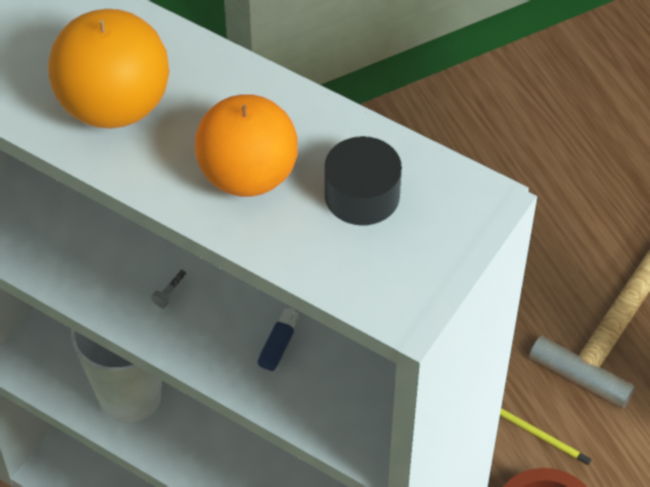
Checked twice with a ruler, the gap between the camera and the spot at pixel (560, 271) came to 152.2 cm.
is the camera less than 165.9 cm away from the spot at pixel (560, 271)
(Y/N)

Y.

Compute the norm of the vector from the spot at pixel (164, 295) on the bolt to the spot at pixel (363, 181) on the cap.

22 cm.

